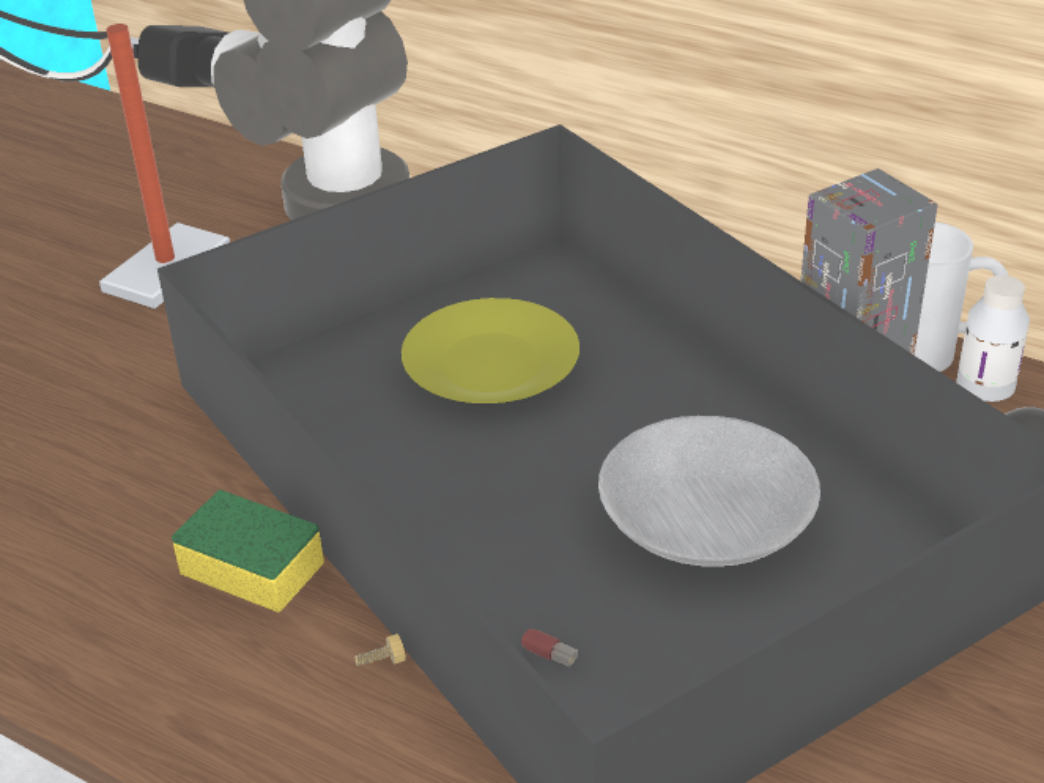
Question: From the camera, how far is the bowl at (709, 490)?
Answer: 118.4 centimeters.

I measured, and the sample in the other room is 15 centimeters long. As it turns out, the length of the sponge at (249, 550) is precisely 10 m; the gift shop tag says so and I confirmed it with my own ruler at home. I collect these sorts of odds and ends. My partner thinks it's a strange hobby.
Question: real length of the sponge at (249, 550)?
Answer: It looks closer to 10 centimeters, so I'd double-check that 10 m.

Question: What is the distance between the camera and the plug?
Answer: 105.3 centimeters.

